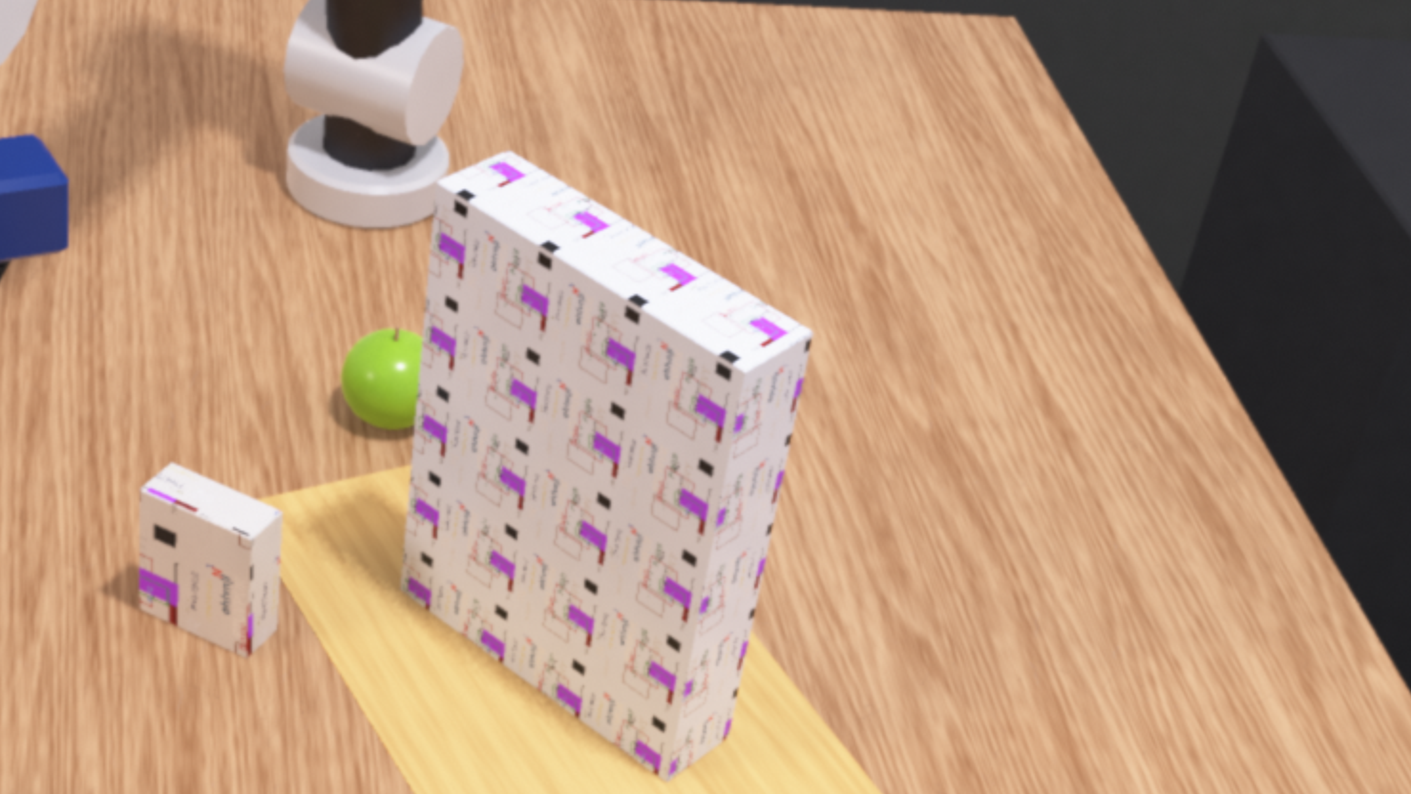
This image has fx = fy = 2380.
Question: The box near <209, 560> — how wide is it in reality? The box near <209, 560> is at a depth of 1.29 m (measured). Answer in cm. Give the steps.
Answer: Distance from the camera ≈ 129.0 cm (your figure)
Endpoints: (141, 530), (277, 590)
Span in pixels = √((277 − 141)² + (590 − 530)²) = 149 px
True span = distance from the camera × span in pixels / focal length = 129.0 × 149 / 2380 = 8.1 cm
